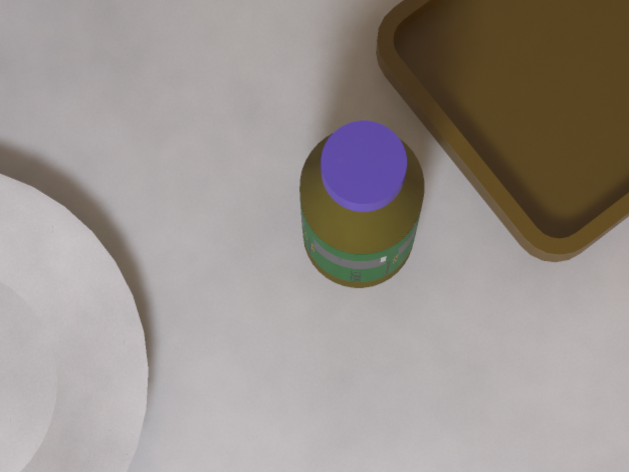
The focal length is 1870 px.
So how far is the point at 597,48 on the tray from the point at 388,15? 9 cm.
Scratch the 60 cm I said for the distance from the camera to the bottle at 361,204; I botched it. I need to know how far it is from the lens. 65 cm.
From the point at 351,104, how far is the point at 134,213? 10.2 cm.
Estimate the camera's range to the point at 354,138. 65.4 cm.
